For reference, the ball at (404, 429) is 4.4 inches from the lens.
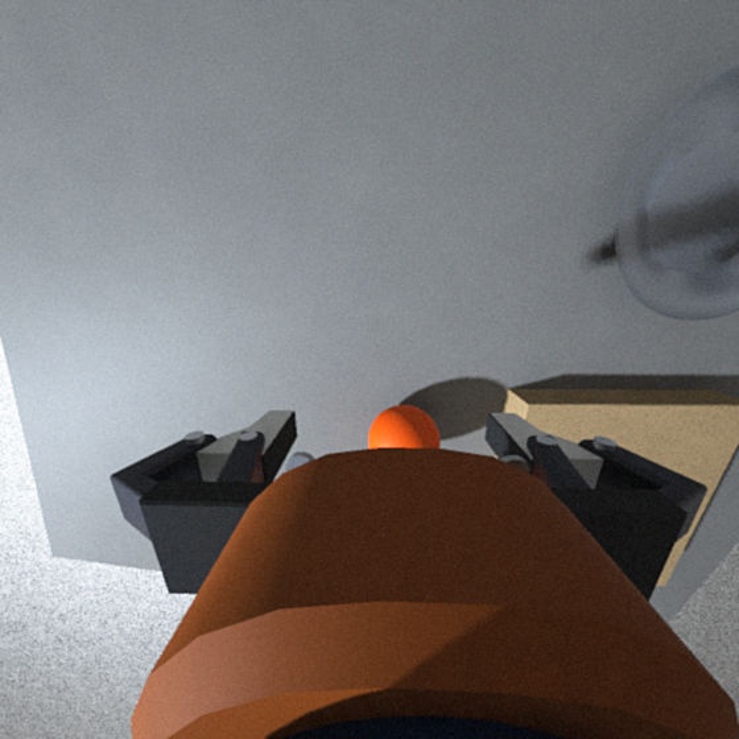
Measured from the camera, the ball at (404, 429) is 4.4 inches away.
